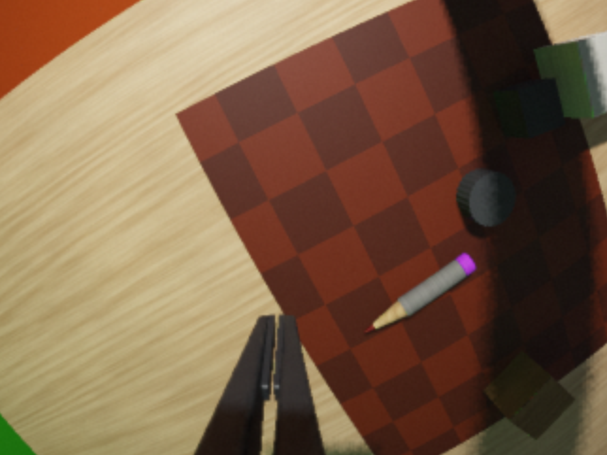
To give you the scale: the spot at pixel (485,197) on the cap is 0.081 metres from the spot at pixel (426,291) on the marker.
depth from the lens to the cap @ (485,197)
~0.308 metres

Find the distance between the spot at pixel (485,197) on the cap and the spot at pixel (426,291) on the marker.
0.081 metres

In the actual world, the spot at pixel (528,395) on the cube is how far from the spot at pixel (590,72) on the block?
~0.257 metres

